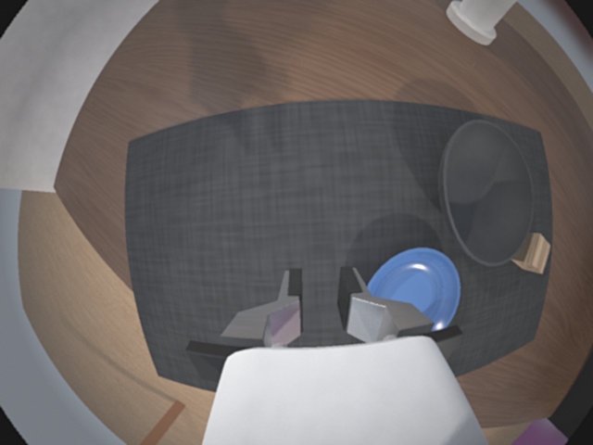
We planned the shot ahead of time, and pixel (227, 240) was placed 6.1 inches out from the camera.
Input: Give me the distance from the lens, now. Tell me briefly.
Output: 6.1 inches from the camera.
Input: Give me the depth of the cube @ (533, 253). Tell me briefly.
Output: 4.1 inches from the camera.
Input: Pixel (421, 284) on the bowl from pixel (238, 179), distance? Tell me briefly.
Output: It comes to 6.2 inches.
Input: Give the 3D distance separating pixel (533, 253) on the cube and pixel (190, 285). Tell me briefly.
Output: I get 11.7 inches.
